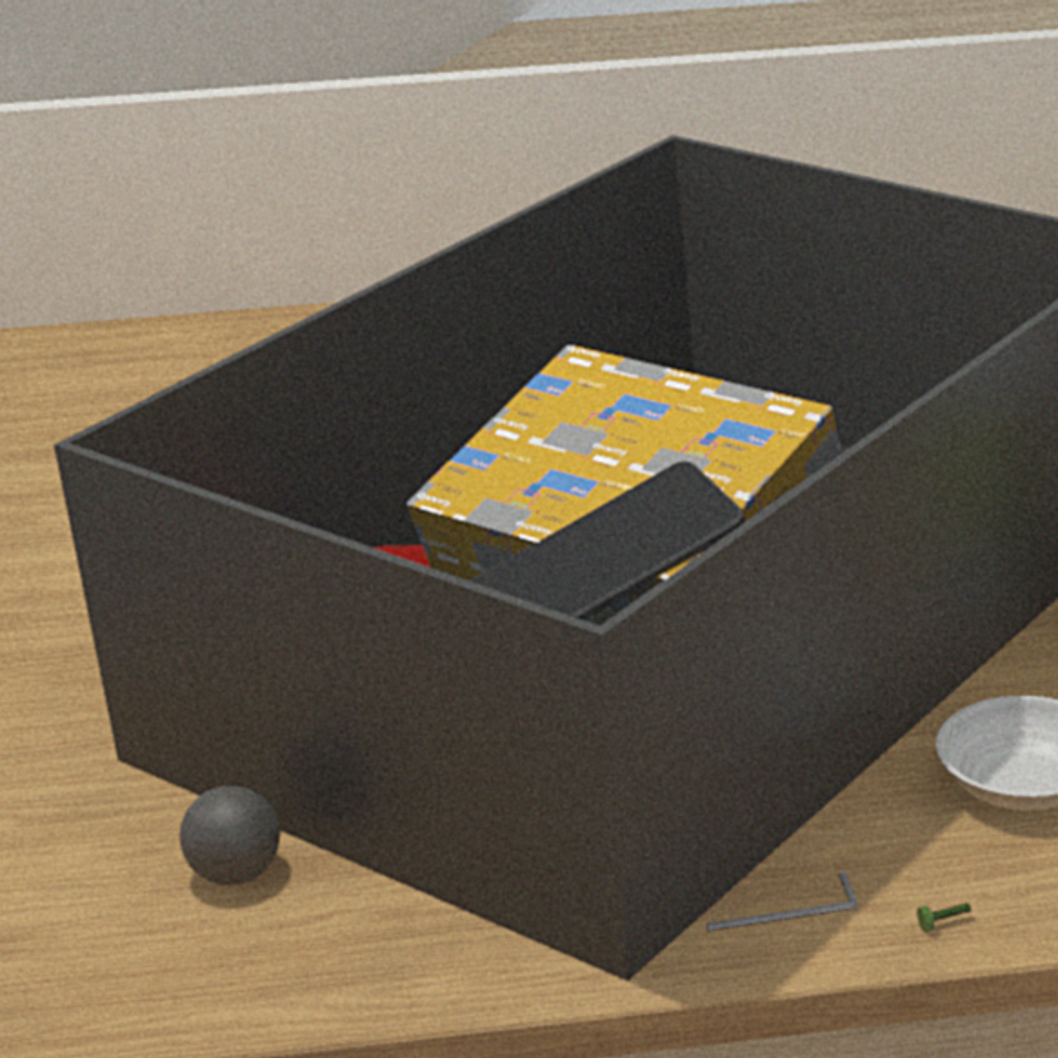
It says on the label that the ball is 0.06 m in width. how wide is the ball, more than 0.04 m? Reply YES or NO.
YES
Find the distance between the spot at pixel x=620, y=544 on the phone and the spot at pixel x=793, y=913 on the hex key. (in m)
About 0.25 m
